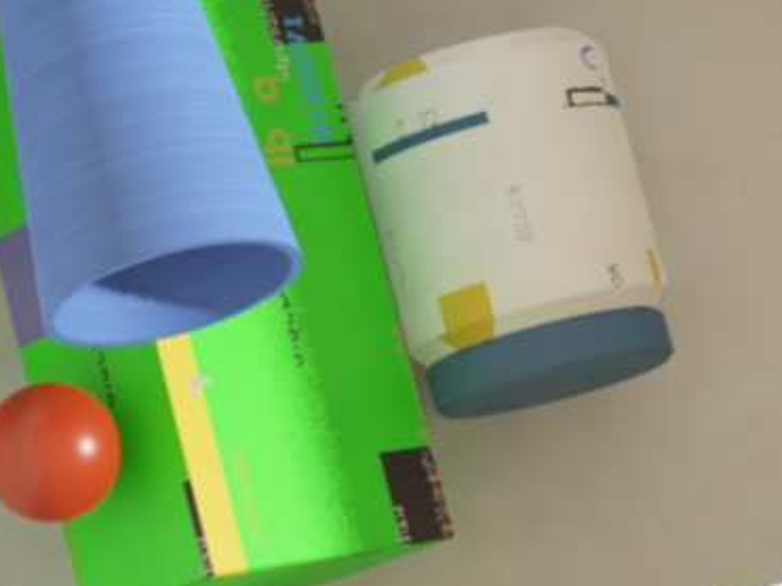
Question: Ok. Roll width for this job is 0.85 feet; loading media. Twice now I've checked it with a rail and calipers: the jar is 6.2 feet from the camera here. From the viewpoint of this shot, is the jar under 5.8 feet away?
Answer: No

